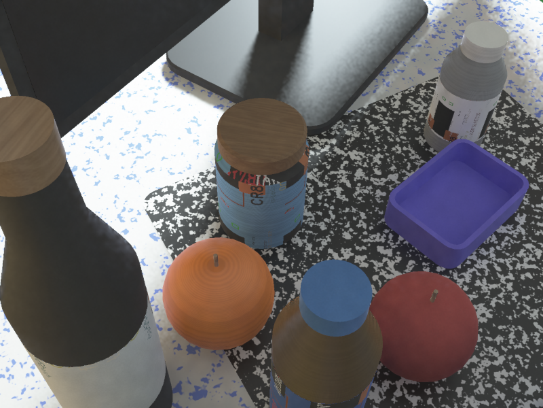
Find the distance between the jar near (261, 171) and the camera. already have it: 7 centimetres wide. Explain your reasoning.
True size = 7.0 cm (your figure)
Edge pixels: (216, 173), (307, 173)
Size in pixels = 307 - 216 = 91 px
Focal length ≈ 650 px
Depth = focal length × true size / size in pixels = 650 × 7.0 / 91 = 50.0 cm
